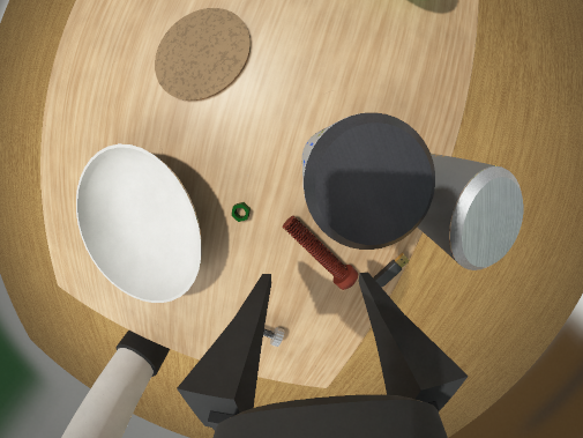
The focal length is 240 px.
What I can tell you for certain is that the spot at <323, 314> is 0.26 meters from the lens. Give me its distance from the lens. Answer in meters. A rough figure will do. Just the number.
0.26
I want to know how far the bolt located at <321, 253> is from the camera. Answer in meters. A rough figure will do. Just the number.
0.21
